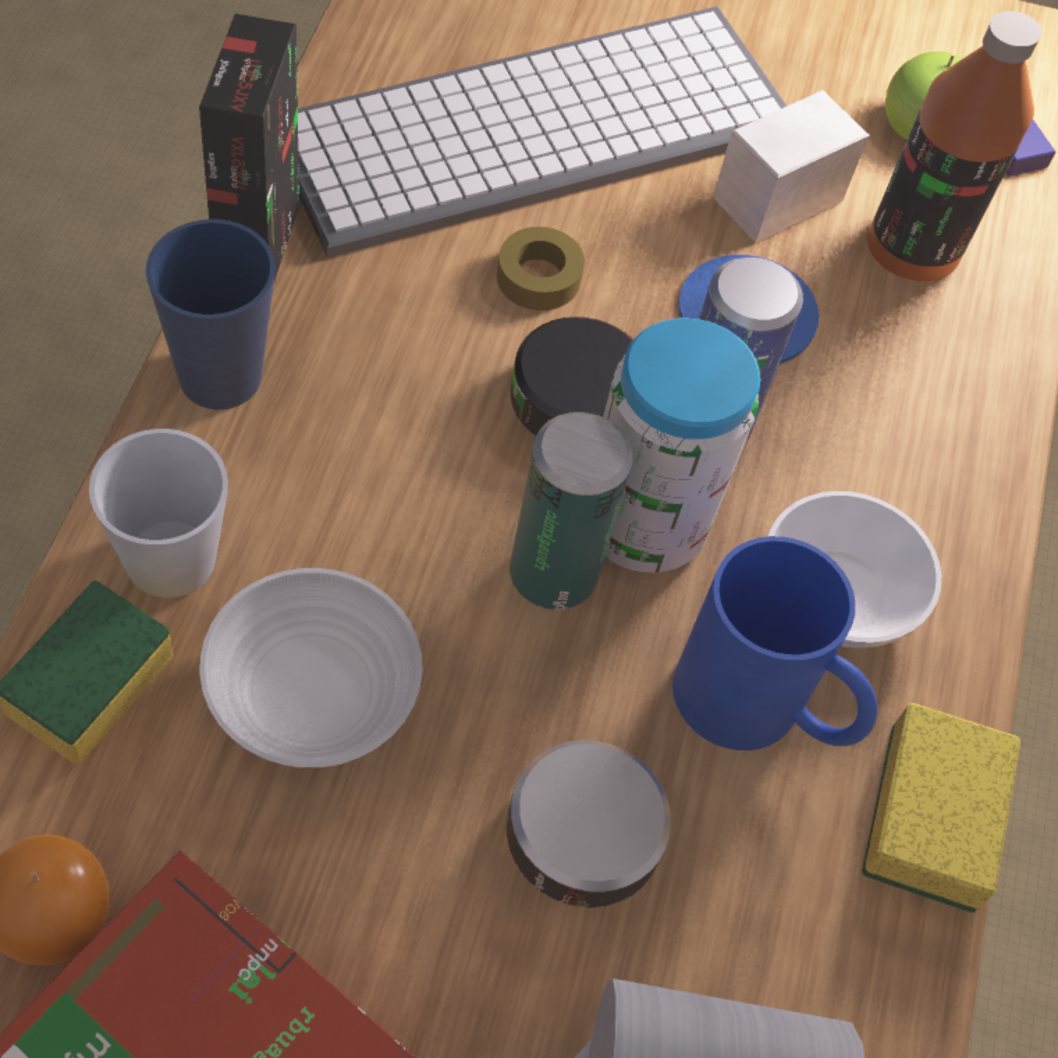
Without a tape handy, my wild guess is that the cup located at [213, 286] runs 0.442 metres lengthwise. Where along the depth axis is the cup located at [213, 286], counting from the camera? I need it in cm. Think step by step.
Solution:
Actual size ≈ 11.5 cm
Endpoints: (195, 222), (250, 397)
Apparent size = √((250 − 195)² + (397 − 222)²) = 183 px
Focal length ≈ 1610 px
Depth = focal length × actual size / apparent size = 1610 × 11.5 / 183 = 101.2 cm
